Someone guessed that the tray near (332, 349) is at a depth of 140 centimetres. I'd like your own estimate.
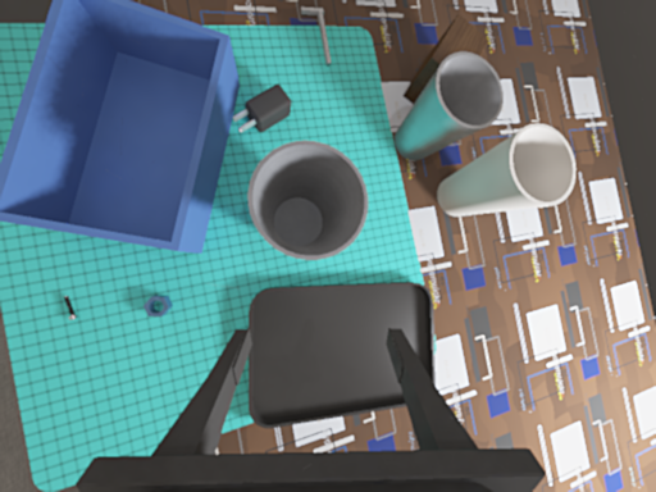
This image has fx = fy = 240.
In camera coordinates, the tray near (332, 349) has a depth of 27.1 centimetres.
